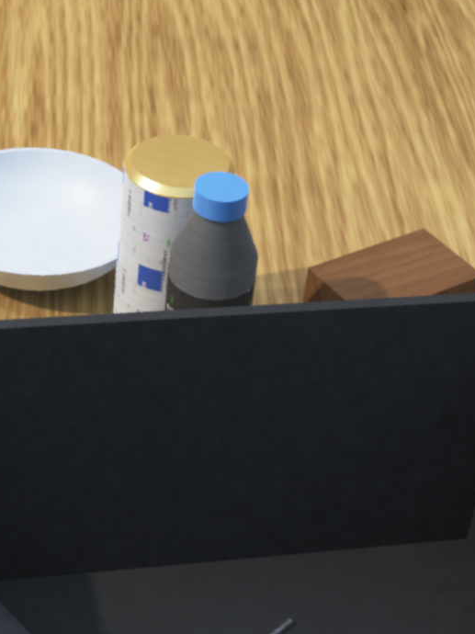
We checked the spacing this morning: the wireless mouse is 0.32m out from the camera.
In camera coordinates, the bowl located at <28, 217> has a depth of 1.103m.
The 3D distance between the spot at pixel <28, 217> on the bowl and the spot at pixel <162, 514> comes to 0.331m.
